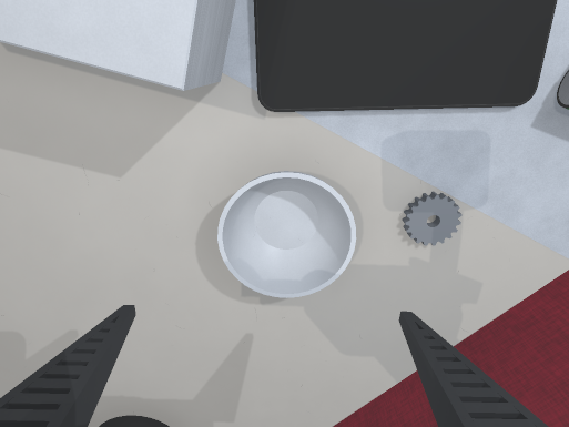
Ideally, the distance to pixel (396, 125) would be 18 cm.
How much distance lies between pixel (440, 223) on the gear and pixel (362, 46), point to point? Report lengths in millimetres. 123
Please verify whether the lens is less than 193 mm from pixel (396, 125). No
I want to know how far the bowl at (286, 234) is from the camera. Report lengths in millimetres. 256
